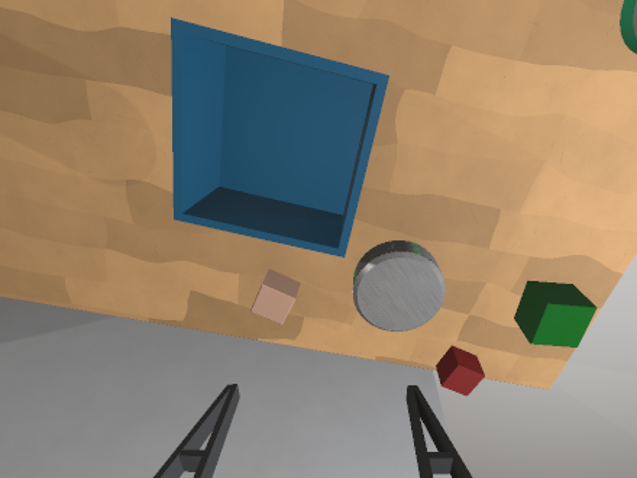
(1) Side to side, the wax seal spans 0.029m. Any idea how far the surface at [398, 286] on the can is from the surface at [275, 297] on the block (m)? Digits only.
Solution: 0.114
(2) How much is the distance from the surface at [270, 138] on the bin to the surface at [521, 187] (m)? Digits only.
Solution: 0.218
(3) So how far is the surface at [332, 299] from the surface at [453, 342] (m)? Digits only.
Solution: 0.143
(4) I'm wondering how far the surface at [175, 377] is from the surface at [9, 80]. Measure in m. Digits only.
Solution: 0.551
